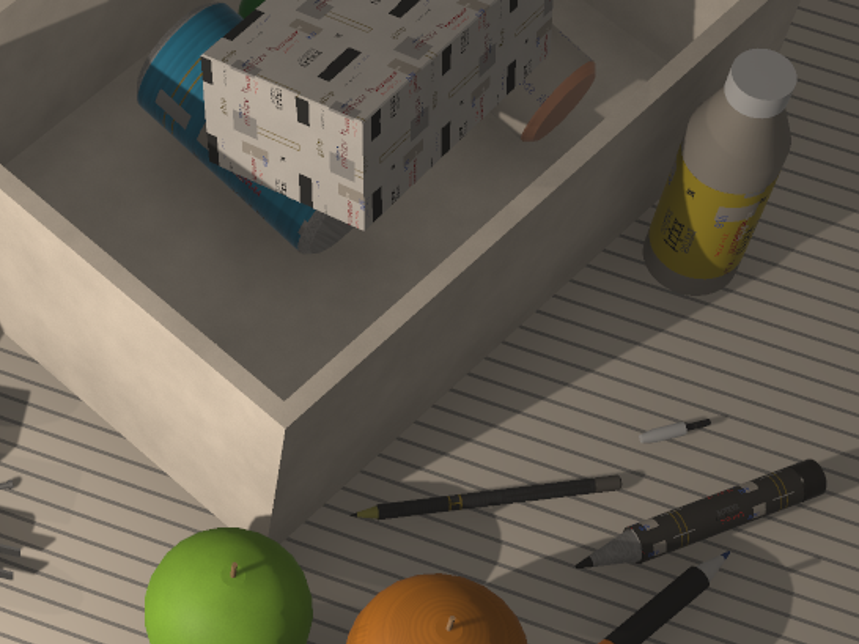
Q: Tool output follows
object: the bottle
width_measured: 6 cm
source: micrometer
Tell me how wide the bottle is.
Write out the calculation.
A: Actual size ≈ 6.0 cm (as stated)
Answer: 6.0 cm
